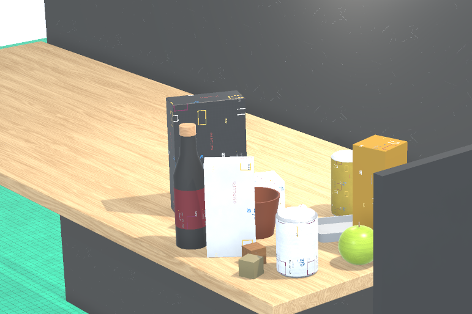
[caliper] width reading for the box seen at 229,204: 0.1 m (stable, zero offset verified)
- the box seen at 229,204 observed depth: 3.17 m
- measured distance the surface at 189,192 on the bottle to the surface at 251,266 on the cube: 0.23 m
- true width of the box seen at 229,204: 0.1 m
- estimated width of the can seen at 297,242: 0.08 m
